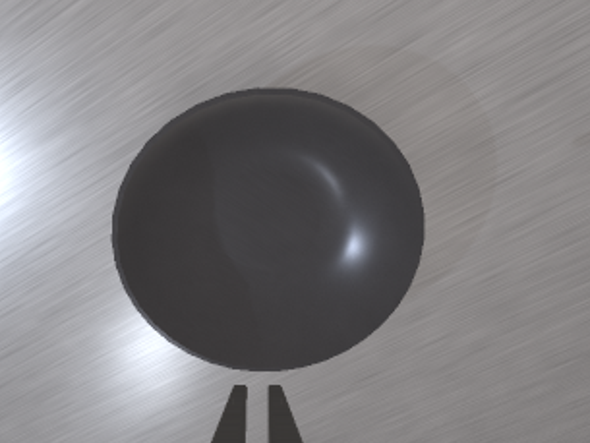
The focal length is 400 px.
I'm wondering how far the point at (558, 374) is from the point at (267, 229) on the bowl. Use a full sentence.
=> As the crow flies, the point at (267, 229) on the bowl to the point at (558, 374) is 27.5 centimetres.
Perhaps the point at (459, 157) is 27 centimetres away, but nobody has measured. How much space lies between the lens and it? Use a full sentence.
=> The camera is separated from the point at (459, 157) by 26.4 centimetres.
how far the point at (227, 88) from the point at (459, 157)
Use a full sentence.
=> The vector from the point at (227, 88) to the point at (459, 157) has a length of 15 centimetres.
